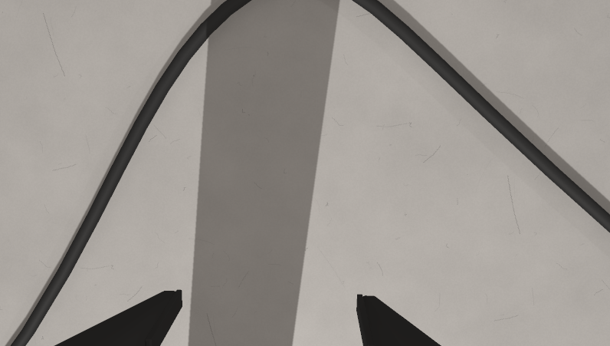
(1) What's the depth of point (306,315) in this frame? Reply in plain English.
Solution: 247 millimetres.
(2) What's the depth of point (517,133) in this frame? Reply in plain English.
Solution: I'd estimate 224 millimetres.
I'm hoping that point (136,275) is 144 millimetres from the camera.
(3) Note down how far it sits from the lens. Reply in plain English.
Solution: It's 246 millimetres away.
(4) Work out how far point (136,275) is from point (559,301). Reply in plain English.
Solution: Close to 219 millimetres.
